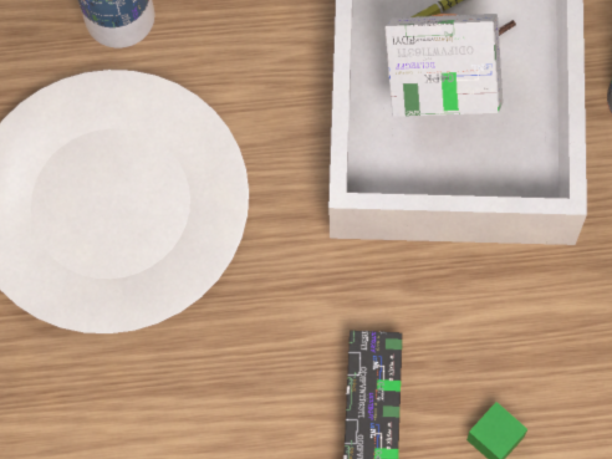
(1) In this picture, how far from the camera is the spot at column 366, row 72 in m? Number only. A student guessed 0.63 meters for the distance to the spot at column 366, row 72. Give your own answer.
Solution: 1.49
